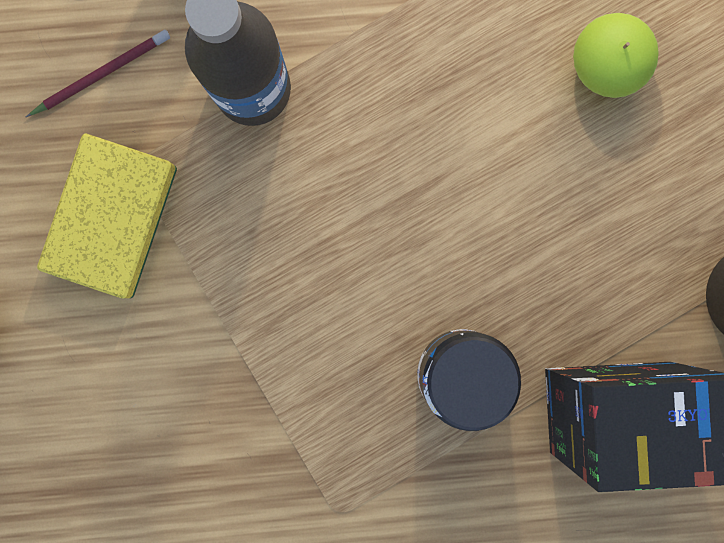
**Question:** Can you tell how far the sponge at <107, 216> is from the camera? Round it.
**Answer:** About 83cm.

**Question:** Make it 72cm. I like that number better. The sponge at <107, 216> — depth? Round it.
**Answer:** It's 83cm away.

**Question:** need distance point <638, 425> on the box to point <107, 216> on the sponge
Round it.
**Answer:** About 41cm, straight-line.

